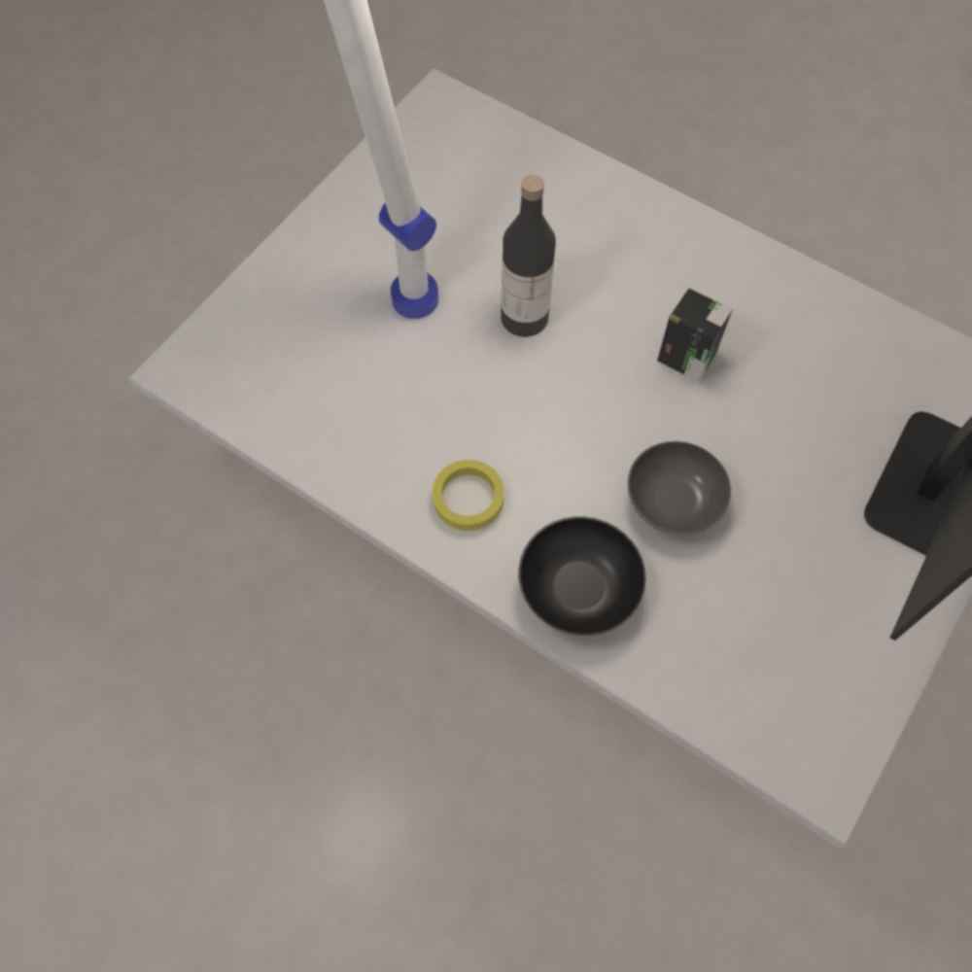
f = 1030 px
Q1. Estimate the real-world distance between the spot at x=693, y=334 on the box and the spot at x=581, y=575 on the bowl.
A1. 39 cm

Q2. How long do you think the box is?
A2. 12 cm

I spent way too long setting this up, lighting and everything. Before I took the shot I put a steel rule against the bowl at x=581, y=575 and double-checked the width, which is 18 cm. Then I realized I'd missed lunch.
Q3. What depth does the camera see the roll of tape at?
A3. 155 cm

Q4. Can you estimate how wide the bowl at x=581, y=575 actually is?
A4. 18 cm

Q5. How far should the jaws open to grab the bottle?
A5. 8 cm

